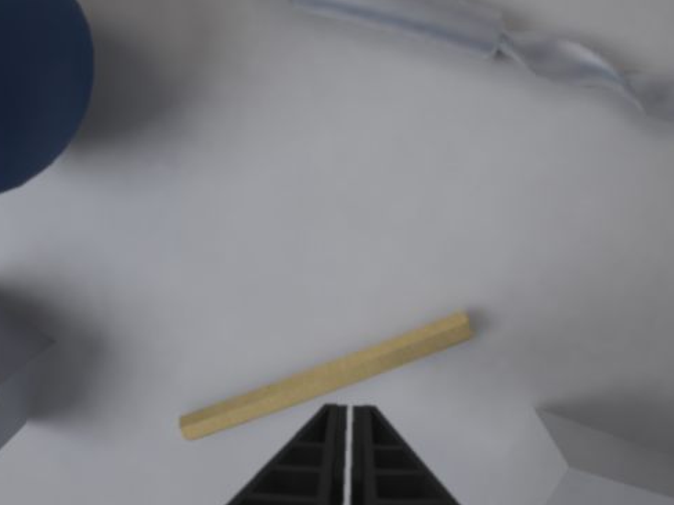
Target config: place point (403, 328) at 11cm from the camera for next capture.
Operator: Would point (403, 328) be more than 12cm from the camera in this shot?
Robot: Yep.
